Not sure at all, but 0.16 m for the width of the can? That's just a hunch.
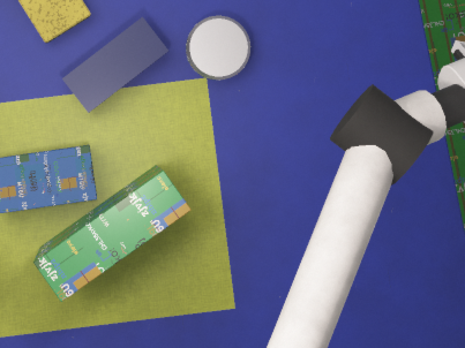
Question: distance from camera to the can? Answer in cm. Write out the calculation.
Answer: Real size ≈ 8.4 cm
Endpoints: (186, 48), (249, 48)
Size in pixels = 249 - 186 = 63 px
Focal length ≈ 1950 px
Depth = focal length · real size / size in pixels = 1950 · 8.4 / 63 = 260.0 cm
